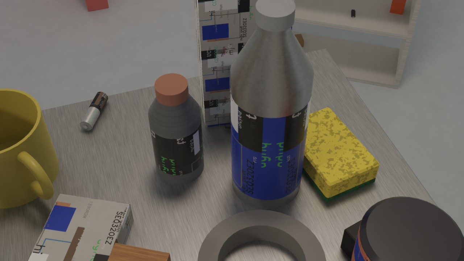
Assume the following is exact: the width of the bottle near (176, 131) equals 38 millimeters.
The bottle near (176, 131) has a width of 38 millimeters.
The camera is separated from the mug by 419 millimeters.
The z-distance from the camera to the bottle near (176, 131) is 417 millimeters.
